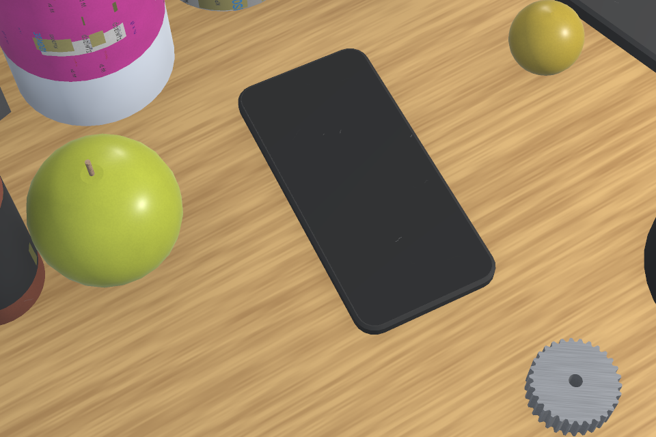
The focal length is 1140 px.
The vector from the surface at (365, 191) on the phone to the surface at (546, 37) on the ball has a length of 12 centimeters.
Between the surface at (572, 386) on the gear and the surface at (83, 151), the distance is 25 centimeters.
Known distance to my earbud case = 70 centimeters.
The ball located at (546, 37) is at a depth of 58 centimeters.
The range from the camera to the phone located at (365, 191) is 57 centimeters.
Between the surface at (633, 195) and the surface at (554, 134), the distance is 5 centimeters.
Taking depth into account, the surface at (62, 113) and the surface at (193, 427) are 18 centimeters apart.
